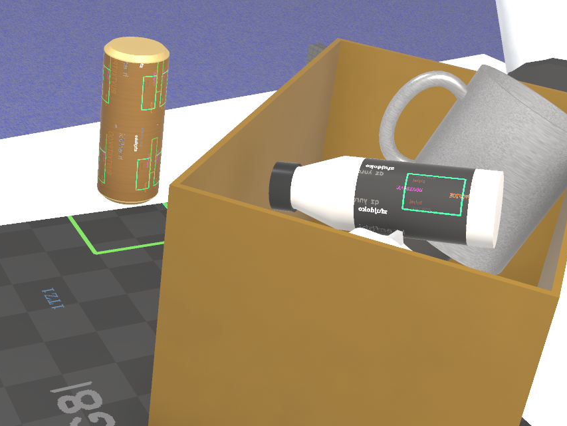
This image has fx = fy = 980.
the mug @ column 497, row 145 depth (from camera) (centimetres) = 60
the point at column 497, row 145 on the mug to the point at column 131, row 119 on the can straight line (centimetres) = 32.2
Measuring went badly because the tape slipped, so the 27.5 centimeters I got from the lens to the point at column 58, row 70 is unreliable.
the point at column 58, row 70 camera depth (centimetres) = 294.3
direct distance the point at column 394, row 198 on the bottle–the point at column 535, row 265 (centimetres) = 26.1
